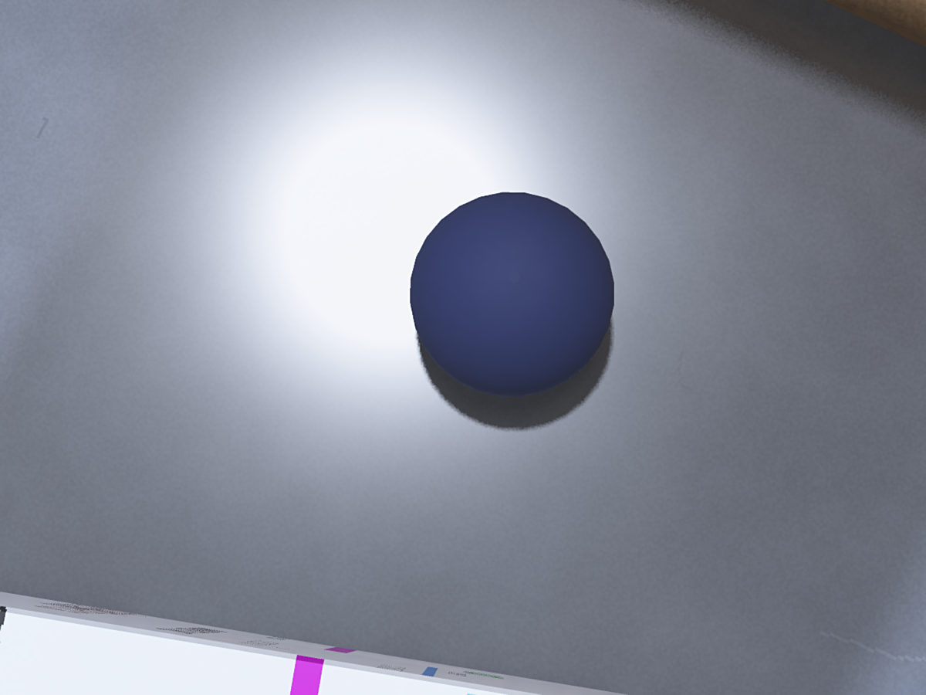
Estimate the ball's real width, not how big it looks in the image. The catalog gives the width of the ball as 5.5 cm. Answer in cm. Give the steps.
Actual span ≈ 5.5 cm (your figure)
There's nothing to calculate: the width is 5.5 cm.
